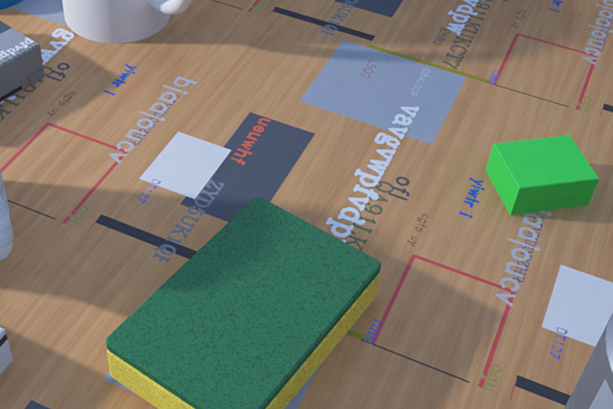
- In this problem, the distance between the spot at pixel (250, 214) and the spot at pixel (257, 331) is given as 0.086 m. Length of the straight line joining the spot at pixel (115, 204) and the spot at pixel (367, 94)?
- about 0.213 m
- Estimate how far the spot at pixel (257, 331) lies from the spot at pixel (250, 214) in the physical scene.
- 0.086 m
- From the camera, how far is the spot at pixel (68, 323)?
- about 0.518 m
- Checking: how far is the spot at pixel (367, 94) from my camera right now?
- about 0.687 m
